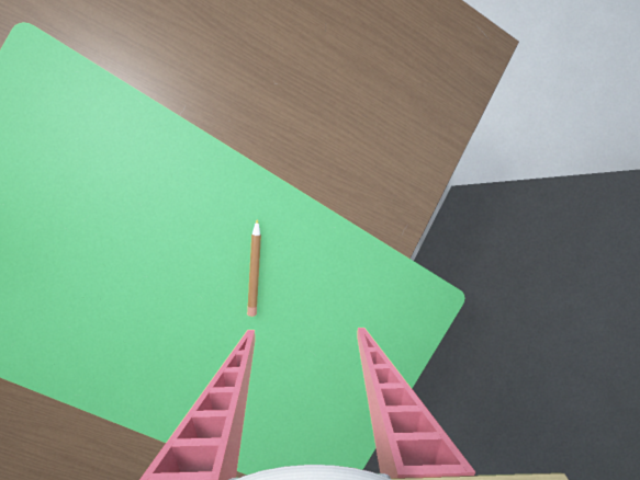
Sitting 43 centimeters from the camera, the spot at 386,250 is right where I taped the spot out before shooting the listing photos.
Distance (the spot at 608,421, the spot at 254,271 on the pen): 54.7 centimeters
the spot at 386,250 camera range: 43 centimeters
